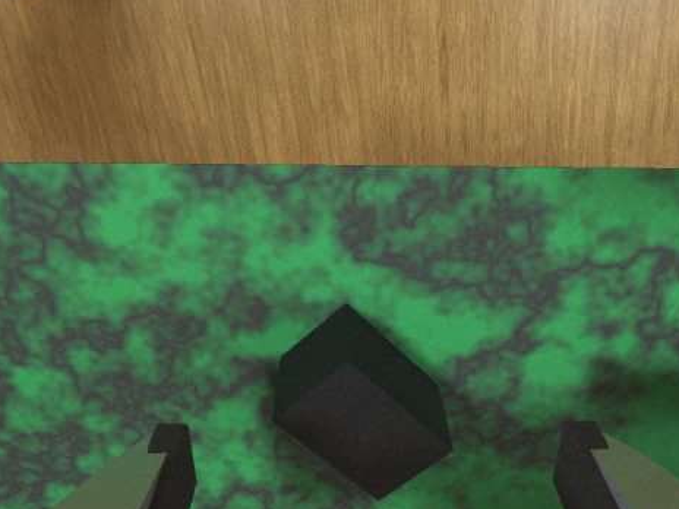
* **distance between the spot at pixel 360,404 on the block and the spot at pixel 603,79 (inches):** 41.1
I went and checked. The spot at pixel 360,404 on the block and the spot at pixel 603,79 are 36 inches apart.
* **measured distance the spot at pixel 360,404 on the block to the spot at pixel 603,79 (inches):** 36
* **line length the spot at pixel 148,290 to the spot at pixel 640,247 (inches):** 4.3
